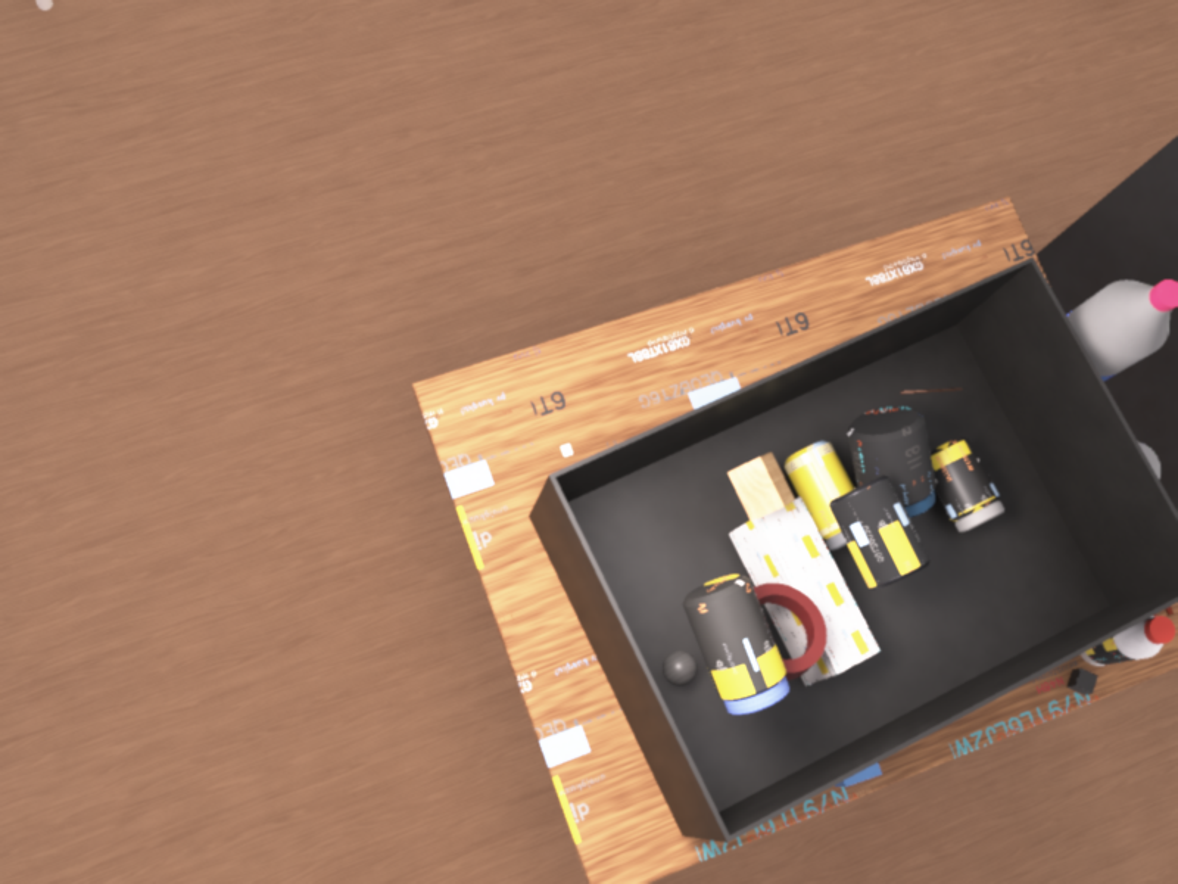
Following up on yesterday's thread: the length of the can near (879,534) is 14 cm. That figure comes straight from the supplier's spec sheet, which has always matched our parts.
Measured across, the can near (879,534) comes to 9 cm.
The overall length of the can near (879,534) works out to 14 cm.
